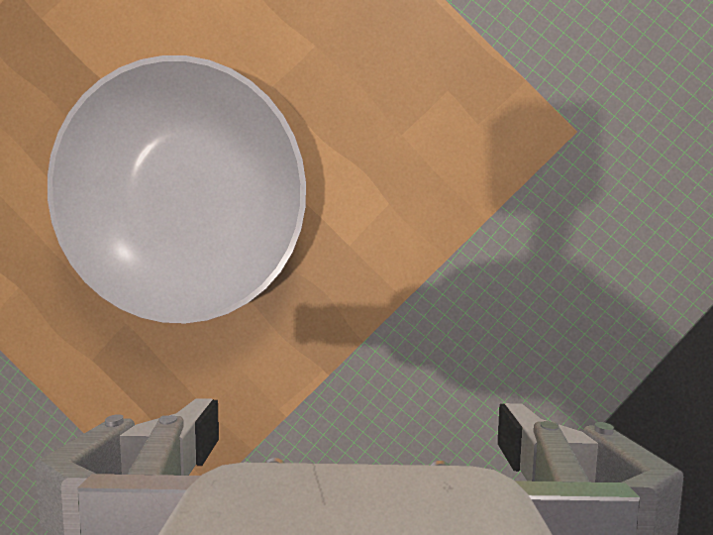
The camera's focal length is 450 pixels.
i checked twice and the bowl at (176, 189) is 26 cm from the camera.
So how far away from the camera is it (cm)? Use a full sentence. The camera sees the bowl at (176, 189) at a depth of 26 cm.
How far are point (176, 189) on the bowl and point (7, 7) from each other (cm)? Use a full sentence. The Euclidean distance from point (176, 189) on the bowl to point (7, 7) measures 15 cm.
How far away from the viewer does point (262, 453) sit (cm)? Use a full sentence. The depth of point (262, 453) is 27 cm.
